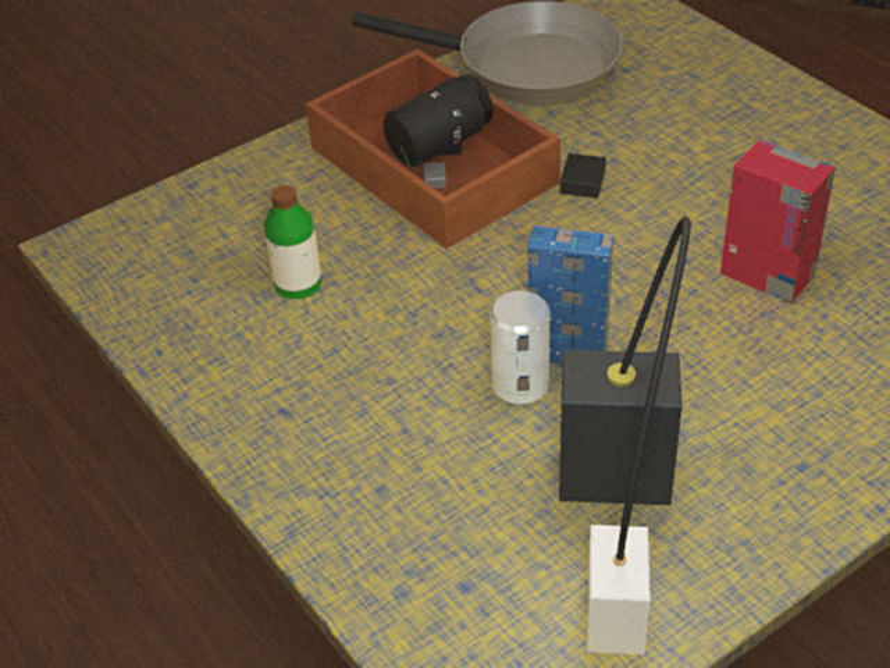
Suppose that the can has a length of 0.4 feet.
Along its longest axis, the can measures 0.4 feet.
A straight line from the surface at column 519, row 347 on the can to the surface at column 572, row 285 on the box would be 0.3 feet long.
